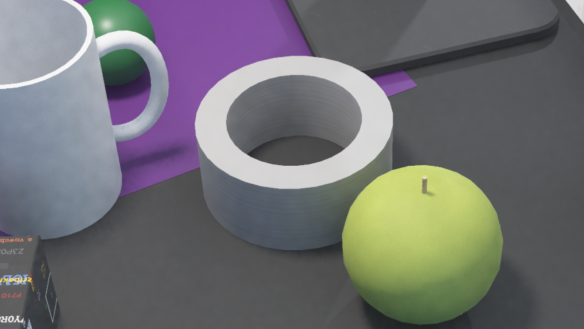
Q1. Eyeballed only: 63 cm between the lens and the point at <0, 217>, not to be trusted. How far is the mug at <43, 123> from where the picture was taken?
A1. 64.4 cm

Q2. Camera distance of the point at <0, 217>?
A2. 69.7 cm

